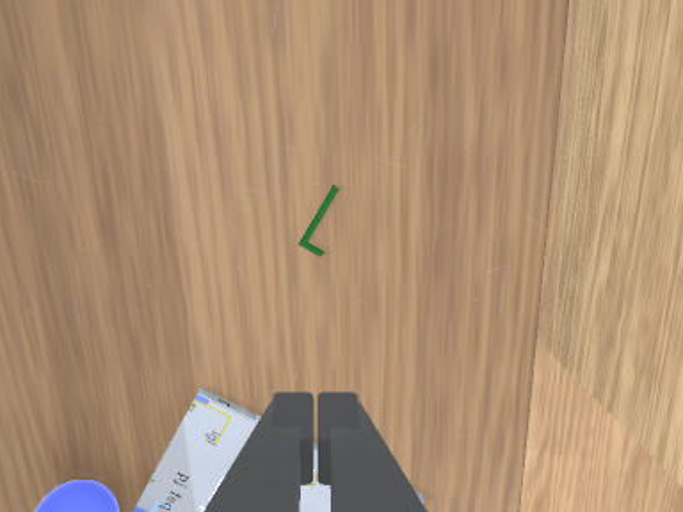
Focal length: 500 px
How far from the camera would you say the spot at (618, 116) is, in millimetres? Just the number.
801
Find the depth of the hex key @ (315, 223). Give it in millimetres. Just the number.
359
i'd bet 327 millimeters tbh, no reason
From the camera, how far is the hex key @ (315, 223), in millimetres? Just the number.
359
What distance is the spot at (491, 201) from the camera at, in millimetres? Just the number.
367
